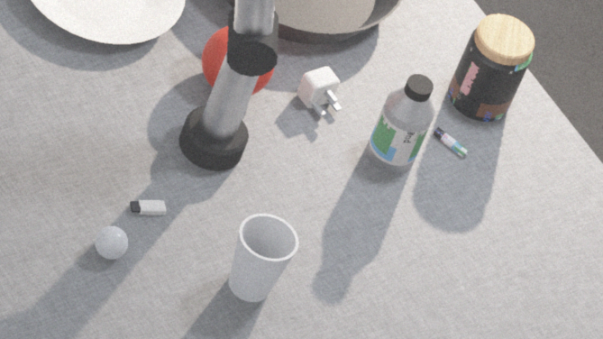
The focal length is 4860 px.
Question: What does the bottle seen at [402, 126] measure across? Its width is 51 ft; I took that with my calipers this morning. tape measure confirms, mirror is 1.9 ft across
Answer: 51 ft can't be right. It looks like about 0.2 ft.

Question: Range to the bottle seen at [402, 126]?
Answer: about 17.4 ft

